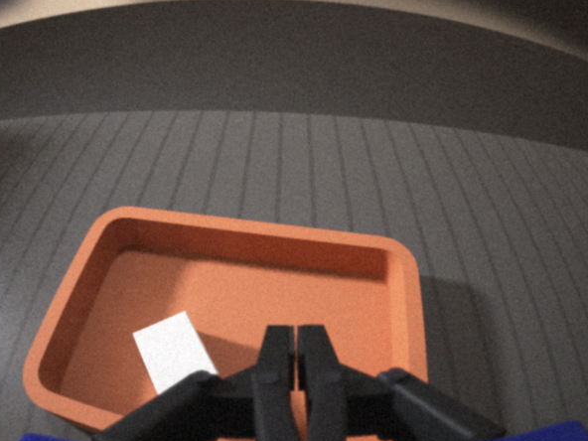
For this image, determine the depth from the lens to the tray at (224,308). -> 17.4 centimeters
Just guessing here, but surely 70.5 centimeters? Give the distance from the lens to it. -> 17.4 centimeters
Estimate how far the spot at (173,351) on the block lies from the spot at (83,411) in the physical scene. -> 4.4 centimeters
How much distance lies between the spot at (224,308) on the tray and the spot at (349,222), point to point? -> 9.1 centimeters
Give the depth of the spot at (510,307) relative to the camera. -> 18.6 centimeters
